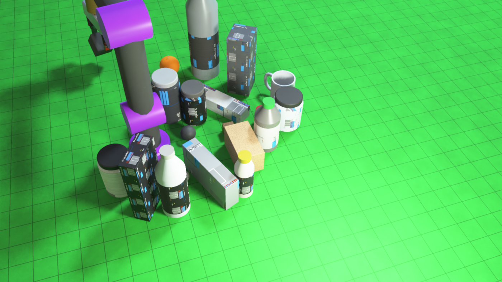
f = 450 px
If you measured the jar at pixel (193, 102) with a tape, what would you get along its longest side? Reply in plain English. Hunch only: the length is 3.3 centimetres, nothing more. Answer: I'd put the jar at pixel (193, 102) at 12.8 centimetres.
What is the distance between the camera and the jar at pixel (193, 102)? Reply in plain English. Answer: I'd say 116.6 centimetres.
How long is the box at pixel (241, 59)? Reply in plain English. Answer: It measures roughly 20.5 centimetres.
